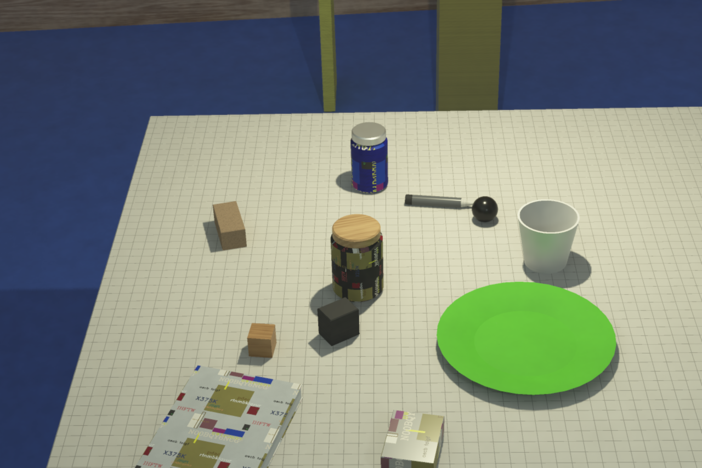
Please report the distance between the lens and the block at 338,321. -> Approx. 1.77 m
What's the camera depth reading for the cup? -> Approx. 1.87 m
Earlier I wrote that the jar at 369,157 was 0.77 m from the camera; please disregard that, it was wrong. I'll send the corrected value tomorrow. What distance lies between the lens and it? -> Approx. 2.06 m
